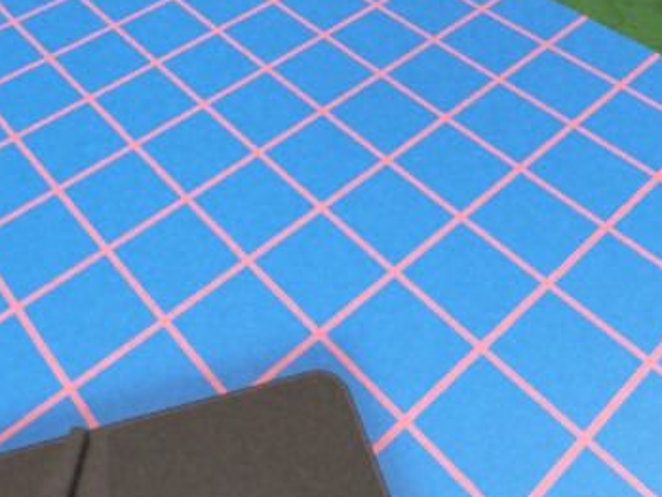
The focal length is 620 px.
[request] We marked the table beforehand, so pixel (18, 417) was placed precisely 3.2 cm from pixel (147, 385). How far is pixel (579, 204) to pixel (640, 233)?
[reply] About 1.7 cm
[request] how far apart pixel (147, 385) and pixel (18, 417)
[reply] 3.2 cm
